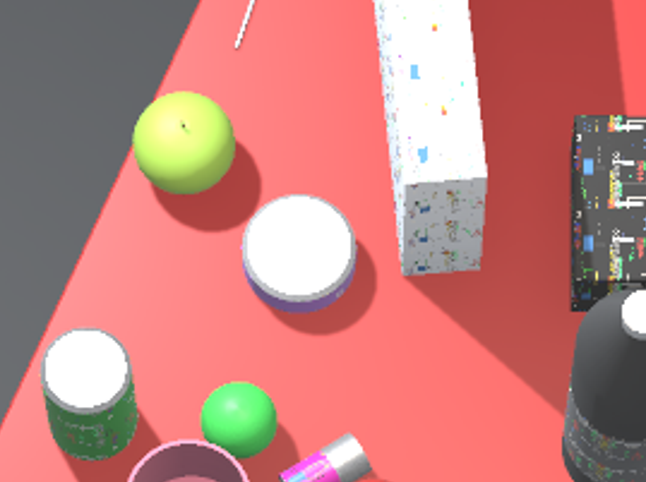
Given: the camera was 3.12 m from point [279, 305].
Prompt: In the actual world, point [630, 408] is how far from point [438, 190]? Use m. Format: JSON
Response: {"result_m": 0.19}

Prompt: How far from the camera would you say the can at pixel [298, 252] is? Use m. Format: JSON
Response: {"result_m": 3.11}

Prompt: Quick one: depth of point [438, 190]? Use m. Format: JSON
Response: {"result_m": 3}

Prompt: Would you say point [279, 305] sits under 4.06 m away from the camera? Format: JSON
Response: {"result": true}

